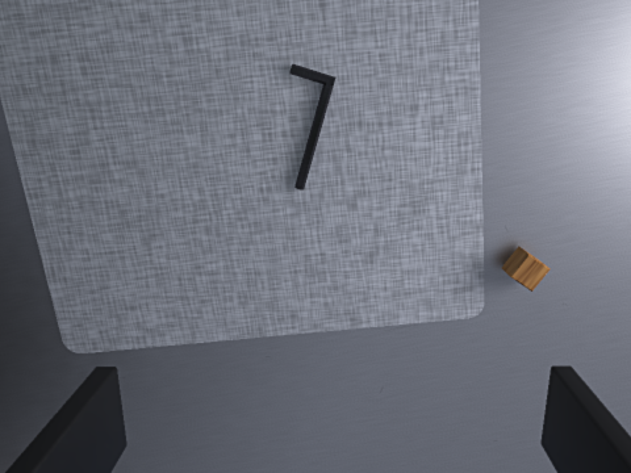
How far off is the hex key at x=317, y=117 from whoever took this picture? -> 35.8 centimetres
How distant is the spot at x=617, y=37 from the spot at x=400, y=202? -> 18.6 centimetres
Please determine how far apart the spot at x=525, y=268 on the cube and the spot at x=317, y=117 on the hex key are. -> 18.4 centimetres
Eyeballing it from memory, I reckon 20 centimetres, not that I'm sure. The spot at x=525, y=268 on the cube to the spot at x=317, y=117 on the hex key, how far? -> 18.4 centimetres
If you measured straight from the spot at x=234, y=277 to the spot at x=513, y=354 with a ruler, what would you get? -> 22.9 centimetres
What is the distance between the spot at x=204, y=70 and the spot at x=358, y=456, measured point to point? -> 33 centimetres
